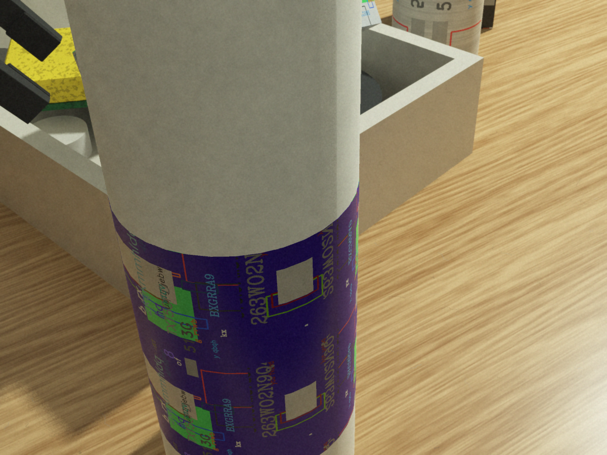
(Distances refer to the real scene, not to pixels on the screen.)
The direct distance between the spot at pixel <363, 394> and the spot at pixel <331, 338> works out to 12 centimetres.
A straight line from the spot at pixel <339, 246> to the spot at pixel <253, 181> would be 5 centimetres long.
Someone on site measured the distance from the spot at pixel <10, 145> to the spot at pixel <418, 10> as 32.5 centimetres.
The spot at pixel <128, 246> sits 26 centimetres from the camera.
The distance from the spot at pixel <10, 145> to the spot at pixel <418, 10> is 32.5 centimetres.
